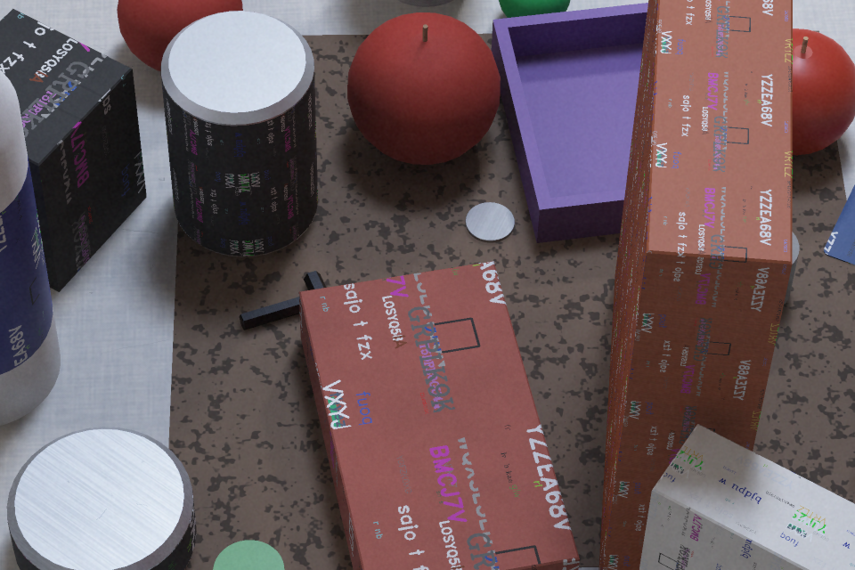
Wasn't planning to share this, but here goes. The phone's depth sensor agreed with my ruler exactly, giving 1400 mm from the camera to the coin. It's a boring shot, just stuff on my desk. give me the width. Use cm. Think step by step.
Depth = 140.0 cm, as given
Opposite edges: (466, 222), (514, 222)
Size in the image = 514 - 466 = 48 px
Focal length ≈ 2560 px
Actual size = depth × size in the image / focal length = 140.0 × 48 / 2560 = 2.6 cm
